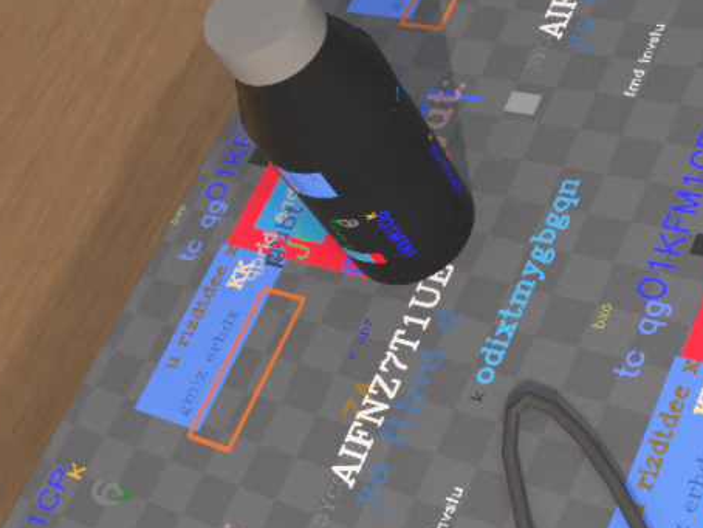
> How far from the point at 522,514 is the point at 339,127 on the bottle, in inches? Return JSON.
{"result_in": 4.6}
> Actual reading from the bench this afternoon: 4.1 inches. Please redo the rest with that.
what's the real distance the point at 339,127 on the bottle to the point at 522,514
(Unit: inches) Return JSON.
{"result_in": 4.1}
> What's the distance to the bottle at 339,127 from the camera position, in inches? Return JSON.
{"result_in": 12.7}
